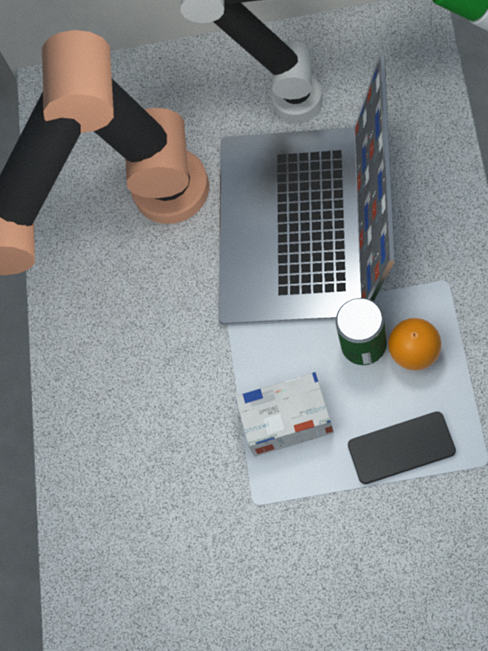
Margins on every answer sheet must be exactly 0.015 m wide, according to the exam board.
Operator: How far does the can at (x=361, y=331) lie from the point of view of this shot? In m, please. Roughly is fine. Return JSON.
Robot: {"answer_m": 1.8}
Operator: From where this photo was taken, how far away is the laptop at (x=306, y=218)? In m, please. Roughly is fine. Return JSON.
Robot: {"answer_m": 2}
